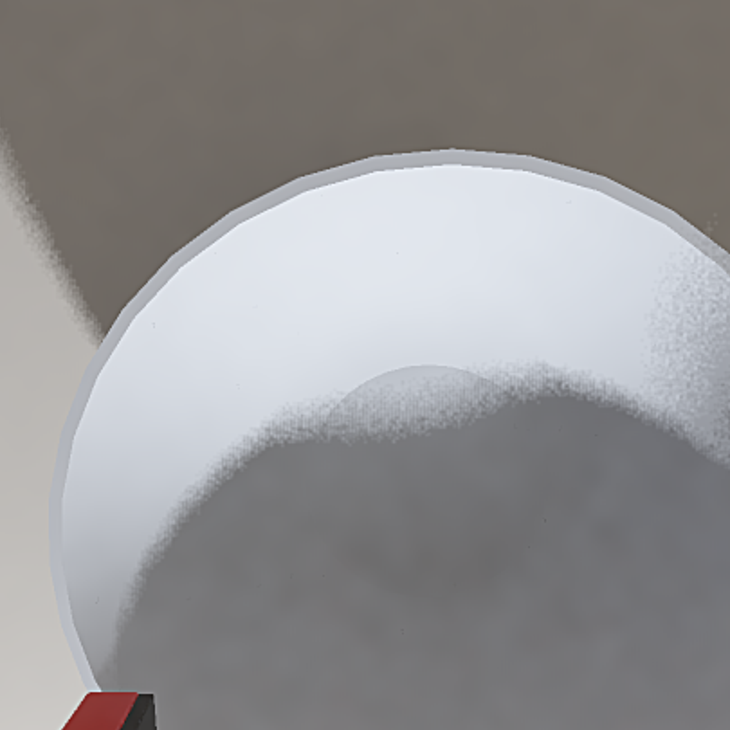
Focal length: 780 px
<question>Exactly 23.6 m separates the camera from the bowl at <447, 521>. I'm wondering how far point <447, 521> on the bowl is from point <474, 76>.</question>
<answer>~12.8 cm.</answer>
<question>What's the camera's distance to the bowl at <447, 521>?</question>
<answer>About 23.6 cm, going by the photo. Is 23.6 m a typo?</answer>
